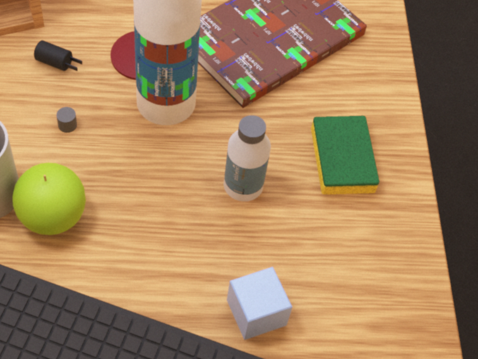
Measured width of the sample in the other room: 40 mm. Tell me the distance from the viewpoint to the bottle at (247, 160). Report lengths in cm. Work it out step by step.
True span ≈ 4.7 cm
Endpoints: (227, 154), (268, 161)
Span in pixels = √((268 − 227)² + (161 − 154)²) = 42 px
Focal length ≈ 850 px
Distance = focal length × true span ÷ span in pixels = 850 × 4.7 ÷ 42 = 95.1 cm
